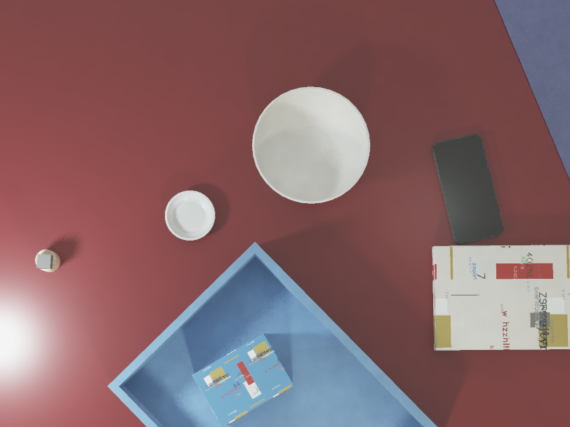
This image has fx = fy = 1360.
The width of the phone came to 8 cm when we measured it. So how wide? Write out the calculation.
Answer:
True size = 8.0 cm (given)
So the width is 8.0 cm.
